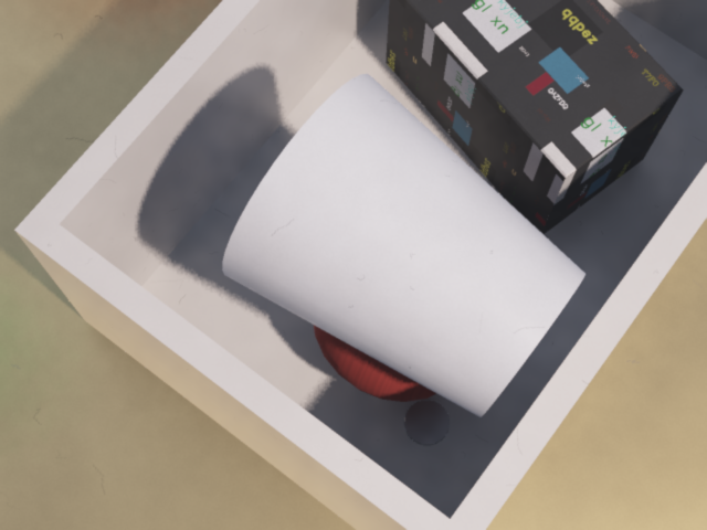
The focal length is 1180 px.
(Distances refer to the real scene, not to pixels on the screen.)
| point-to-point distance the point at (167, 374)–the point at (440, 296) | 0.16 m. |
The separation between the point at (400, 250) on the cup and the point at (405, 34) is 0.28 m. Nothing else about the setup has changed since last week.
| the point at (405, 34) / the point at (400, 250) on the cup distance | 0.28 m. |
